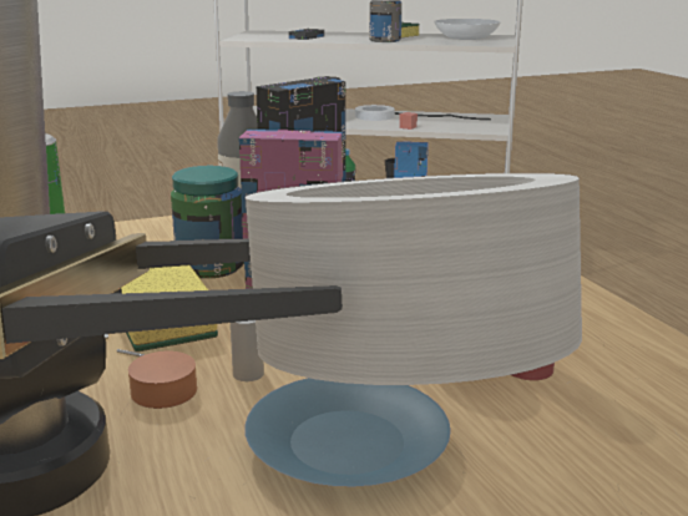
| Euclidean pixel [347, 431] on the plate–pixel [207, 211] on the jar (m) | 0.33 |
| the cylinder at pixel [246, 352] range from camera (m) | 0.66 |
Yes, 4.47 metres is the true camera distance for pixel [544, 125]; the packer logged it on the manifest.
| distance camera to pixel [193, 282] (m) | 0.74 |
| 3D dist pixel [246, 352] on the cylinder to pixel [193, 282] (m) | 0.13 |
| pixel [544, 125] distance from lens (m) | 4.47 |
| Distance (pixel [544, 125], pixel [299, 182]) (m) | 3.93 |
